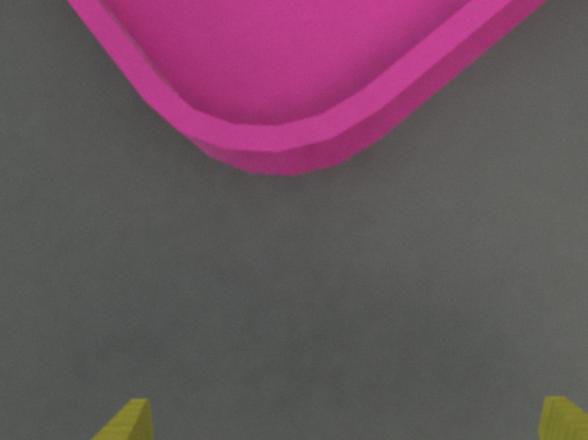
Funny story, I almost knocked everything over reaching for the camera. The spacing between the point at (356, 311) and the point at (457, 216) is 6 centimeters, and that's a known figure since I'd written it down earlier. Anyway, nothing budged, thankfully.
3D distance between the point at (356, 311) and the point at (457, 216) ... 6 centimeters
